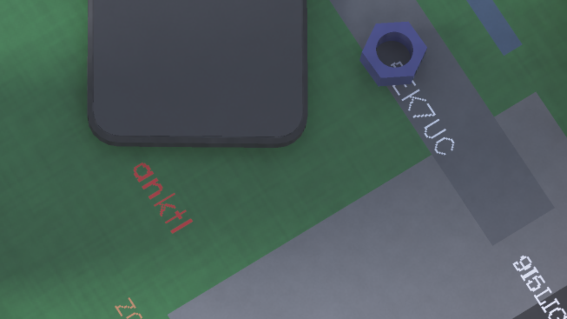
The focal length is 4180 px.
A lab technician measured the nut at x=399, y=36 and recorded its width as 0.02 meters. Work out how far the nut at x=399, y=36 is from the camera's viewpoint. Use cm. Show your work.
Actual span ≈ 2.0 cm, as given
Edges: (367, 40), (418, 66)
Apparent span = √((418 - 367)² + (66 - 40)²) = 57 px
Depth = focal length × actual span / apparent span = 4180 × 2.0 / 57 = 146.7 cm
